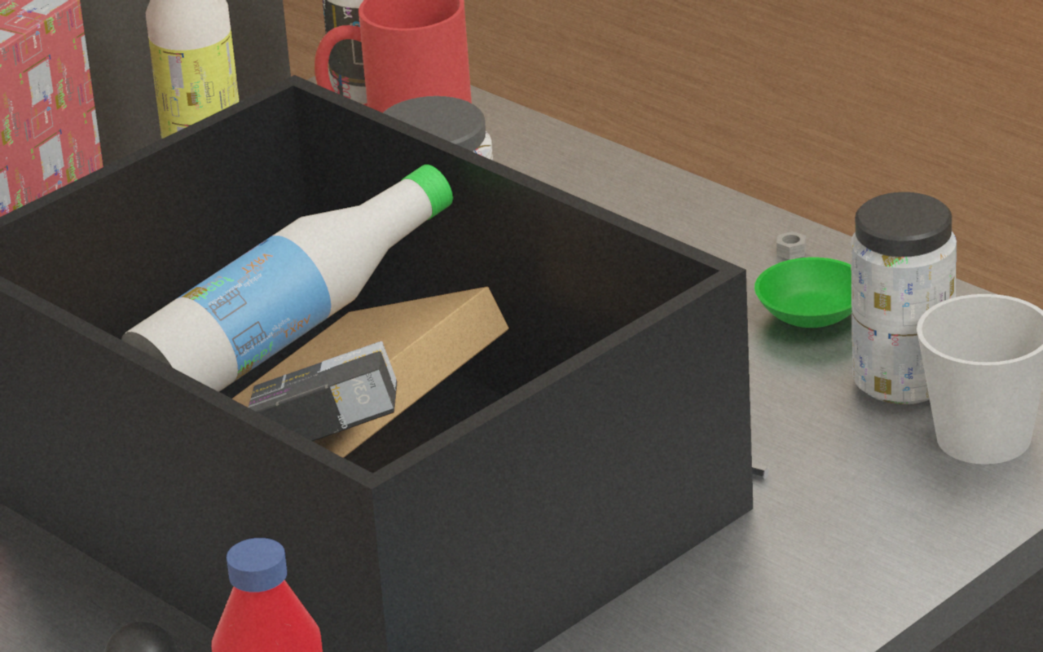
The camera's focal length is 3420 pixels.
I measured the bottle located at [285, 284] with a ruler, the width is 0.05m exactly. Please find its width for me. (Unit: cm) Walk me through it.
Real size = 5.0 cm (given)
There's nothing to calculate: the width is 5.0 cm.
